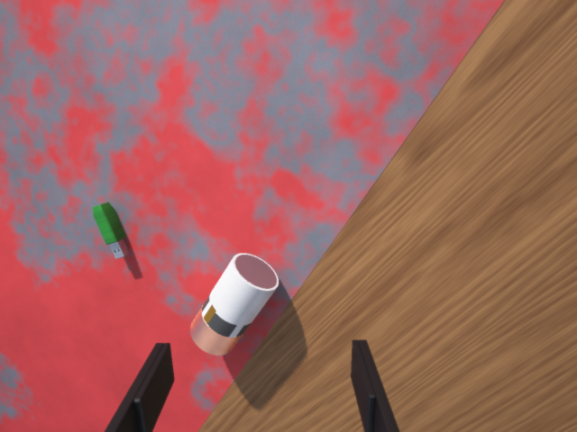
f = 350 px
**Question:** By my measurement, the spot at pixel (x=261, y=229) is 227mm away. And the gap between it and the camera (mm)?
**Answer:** 227mm

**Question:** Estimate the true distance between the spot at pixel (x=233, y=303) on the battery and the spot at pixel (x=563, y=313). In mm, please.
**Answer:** around 187mm

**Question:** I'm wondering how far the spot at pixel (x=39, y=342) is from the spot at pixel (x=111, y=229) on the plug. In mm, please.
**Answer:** around 157mm

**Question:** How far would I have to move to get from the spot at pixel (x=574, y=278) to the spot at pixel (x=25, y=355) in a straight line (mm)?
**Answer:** around 425mm

